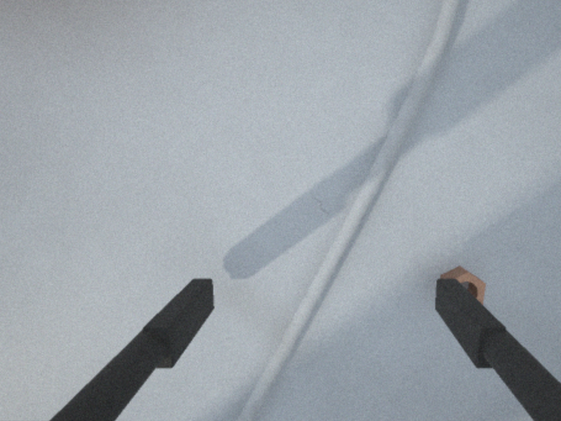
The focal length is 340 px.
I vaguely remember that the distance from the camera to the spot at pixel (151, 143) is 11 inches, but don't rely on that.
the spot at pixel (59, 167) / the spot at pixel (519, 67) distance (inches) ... 7.3
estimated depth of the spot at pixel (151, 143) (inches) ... 5.6
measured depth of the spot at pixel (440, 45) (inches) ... 4.6
